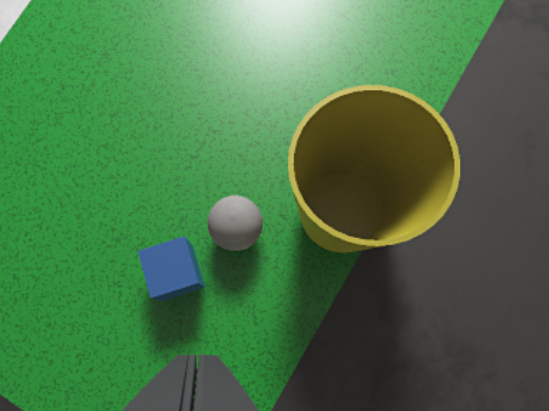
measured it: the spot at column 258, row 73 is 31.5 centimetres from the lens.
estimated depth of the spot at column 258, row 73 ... 31.5 centimetres
